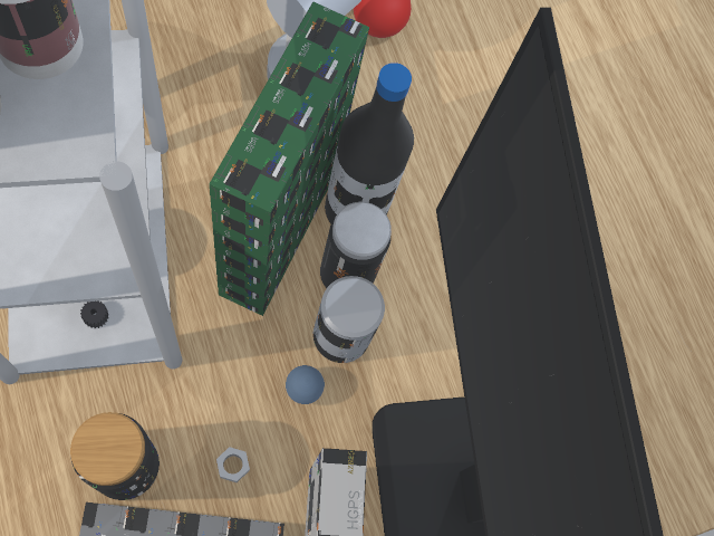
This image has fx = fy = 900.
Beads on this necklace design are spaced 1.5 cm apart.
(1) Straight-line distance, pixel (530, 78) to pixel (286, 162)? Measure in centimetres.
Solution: 21.7
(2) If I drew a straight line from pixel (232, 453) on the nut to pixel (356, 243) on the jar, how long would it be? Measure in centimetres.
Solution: 26.3
